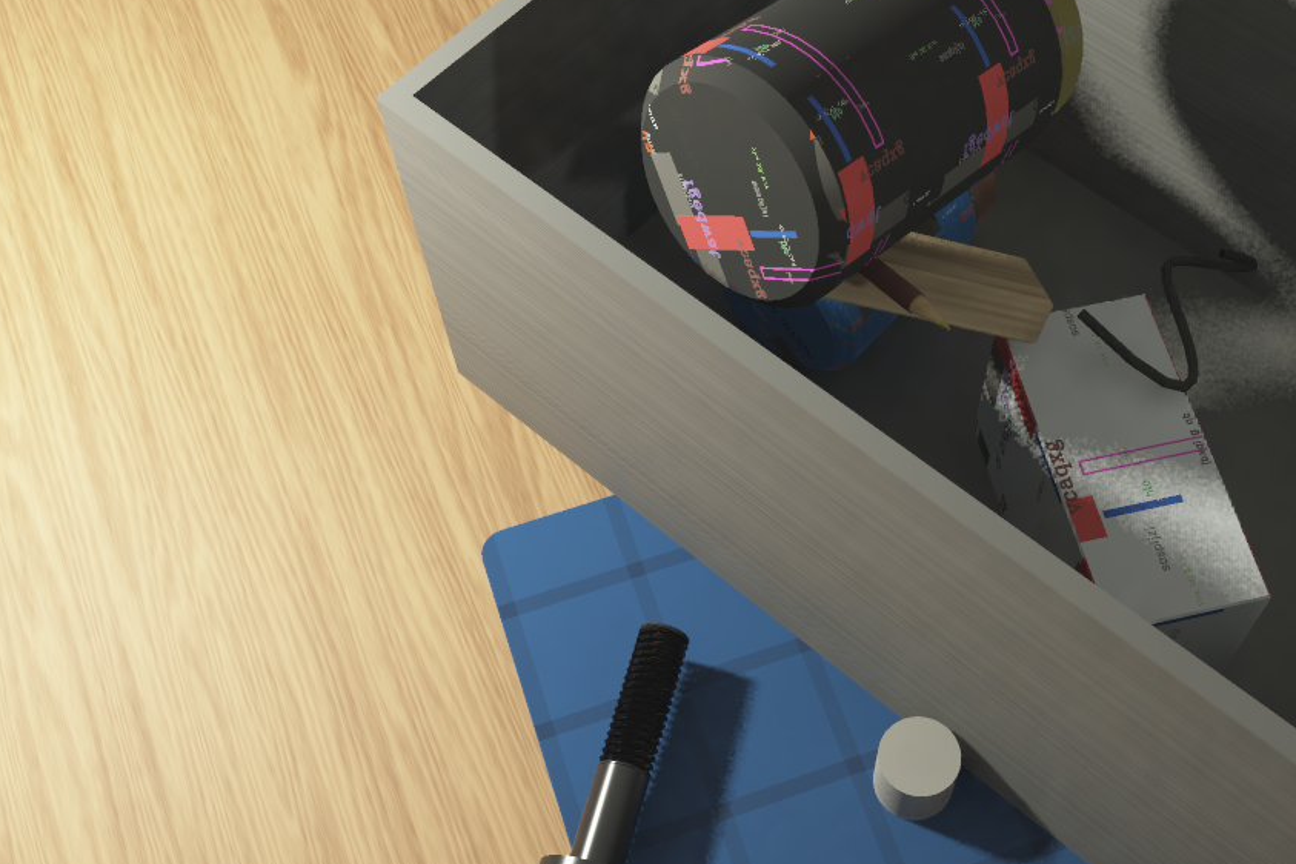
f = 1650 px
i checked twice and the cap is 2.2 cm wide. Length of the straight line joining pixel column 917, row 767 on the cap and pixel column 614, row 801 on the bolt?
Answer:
8.2 cm
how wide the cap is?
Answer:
2.2 cm
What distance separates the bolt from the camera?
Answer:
44.3 cm
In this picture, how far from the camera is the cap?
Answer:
44.9 cm
